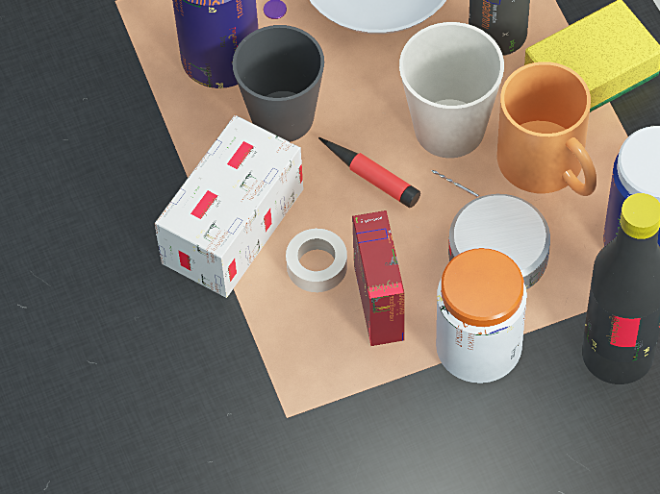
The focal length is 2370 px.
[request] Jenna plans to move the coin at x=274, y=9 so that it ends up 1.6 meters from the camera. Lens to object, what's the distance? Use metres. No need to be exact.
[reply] 2.1 meters.
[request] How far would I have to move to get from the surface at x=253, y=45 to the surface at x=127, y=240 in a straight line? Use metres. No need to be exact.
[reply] 0.2 meters.
